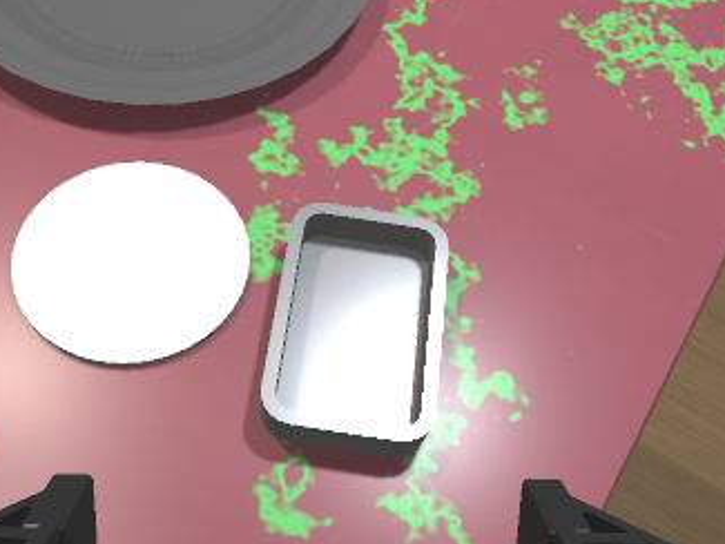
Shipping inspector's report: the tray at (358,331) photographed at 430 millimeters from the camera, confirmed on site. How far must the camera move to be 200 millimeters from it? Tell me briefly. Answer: It works out to 230 millimeters.
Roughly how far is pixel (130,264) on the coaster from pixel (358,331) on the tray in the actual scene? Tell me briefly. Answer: It comes to 125 millimeters.
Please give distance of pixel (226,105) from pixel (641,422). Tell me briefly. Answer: It comes to 294 millimeters.
